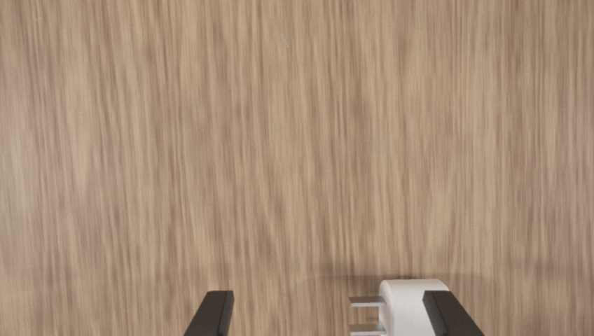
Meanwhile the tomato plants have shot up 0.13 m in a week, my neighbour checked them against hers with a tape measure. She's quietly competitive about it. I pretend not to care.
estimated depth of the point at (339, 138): 0.149 m
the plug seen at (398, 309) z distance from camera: 0.135 m
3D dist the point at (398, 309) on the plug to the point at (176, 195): 0.107 m
